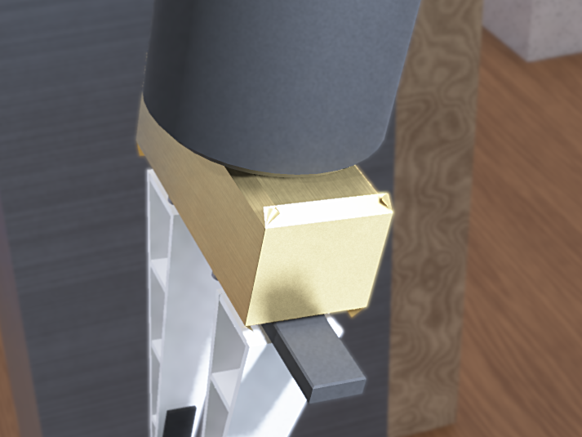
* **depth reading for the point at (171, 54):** 0.289 metres.
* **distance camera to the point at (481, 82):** 2.478 metres.
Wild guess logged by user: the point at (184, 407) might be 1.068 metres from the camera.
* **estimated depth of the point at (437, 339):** 1.541 metres.
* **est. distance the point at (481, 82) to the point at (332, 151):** 2.229 metres.
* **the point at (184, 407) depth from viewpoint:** 0.402 metres.
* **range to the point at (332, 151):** 0.294 metres.
